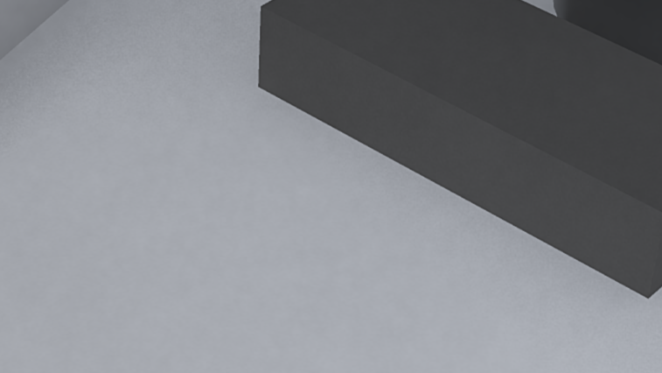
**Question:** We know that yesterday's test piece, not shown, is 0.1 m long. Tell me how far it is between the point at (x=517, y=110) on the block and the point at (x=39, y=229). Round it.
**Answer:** 0.09 m

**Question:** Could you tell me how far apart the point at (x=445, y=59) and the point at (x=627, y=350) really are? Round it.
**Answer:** 0.07 m

